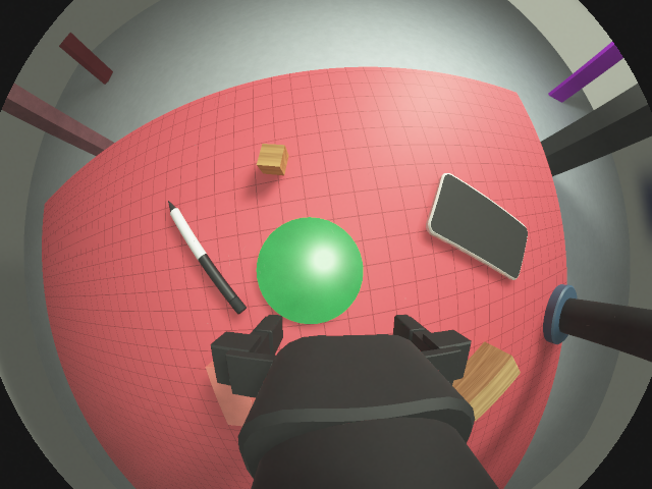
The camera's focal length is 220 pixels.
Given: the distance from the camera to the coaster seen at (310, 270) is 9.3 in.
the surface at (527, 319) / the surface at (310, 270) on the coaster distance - 14.1 in
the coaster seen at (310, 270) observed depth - 9.3 in
